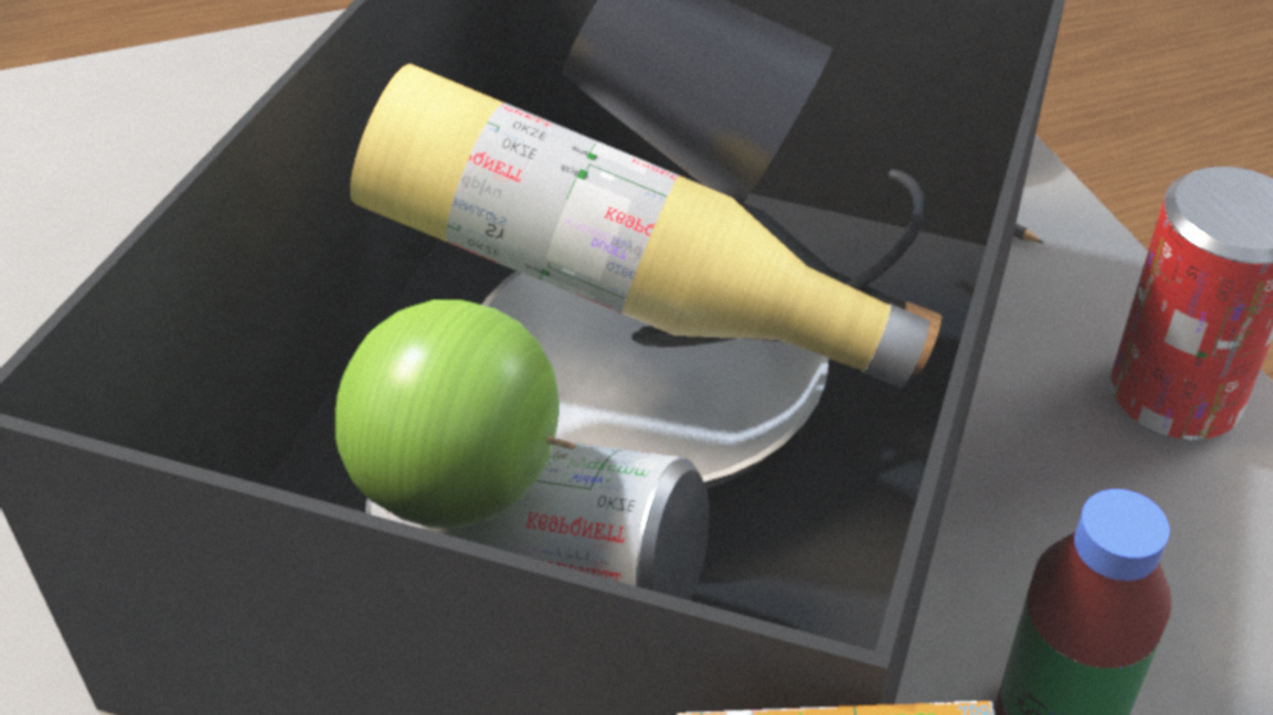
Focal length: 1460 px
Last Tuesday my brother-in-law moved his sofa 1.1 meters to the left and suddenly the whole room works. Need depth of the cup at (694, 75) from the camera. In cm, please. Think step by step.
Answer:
Actual size ≈ 6.7 cm
Opposite edges: (651, 142), (728, 2)
Apparent size = √((728 - 651)² + (142 - 2)²) = 160 px
Depth = focal length · actual size / apparent size = 1460 · 6.7 / 160 = 61.1 cm
